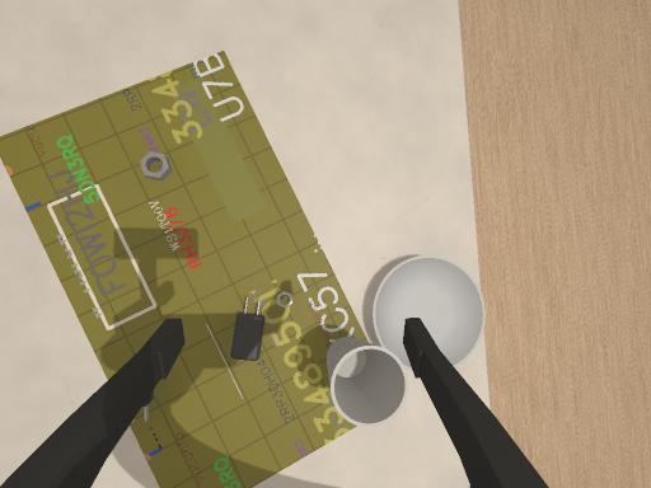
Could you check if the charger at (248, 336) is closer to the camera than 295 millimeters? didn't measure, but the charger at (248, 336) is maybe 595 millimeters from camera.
no
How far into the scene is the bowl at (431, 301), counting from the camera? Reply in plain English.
The camera is separated from the bowl at (431, 301) by 415 millimeters.
